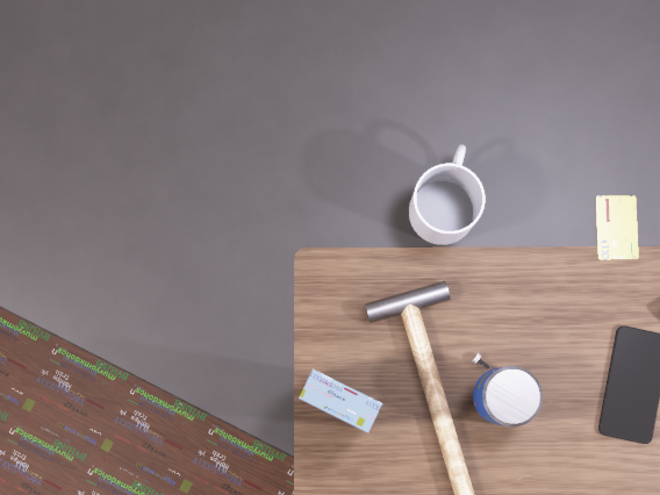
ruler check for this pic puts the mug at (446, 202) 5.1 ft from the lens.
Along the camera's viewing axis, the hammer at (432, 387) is 4.9 ft out.
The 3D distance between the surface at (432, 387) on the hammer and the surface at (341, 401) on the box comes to 0.6 ft.
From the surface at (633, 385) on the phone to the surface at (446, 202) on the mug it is 1.1 ft.
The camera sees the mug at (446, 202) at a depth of 5.1 ft.
